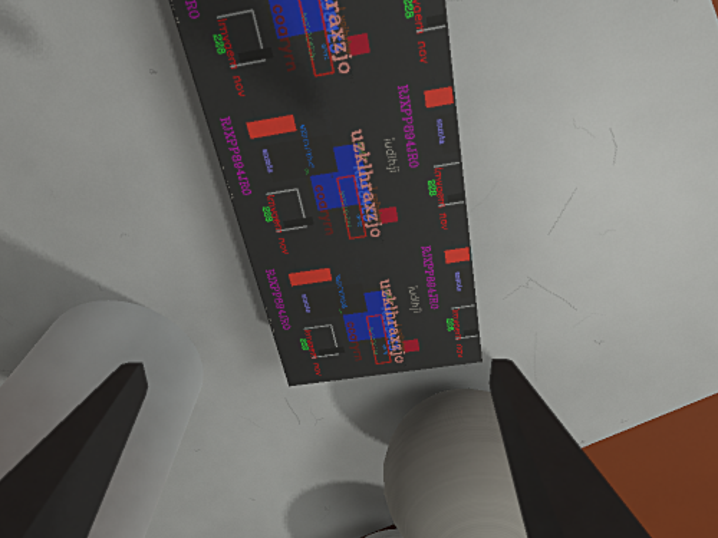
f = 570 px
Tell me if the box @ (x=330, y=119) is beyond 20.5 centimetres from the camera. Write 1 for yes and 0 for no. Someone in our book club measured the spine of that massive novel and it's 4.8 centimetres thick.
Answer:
0.
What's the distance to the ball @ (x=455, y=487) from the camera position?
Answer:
About 20.2 centimetres.
